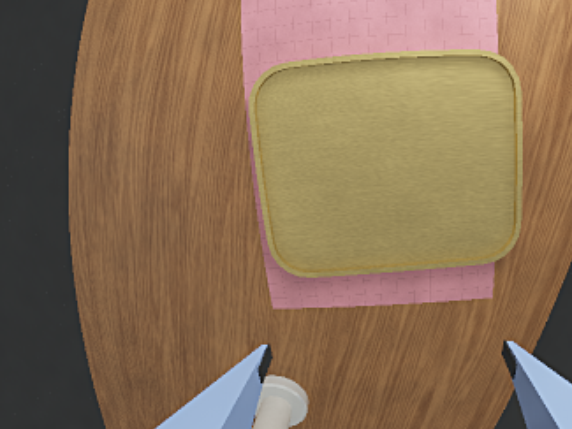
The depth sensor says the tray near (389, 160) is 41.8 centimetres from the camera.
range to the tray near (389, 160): 41.8 centimetres
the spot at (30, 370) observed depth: 210.5 centimetres
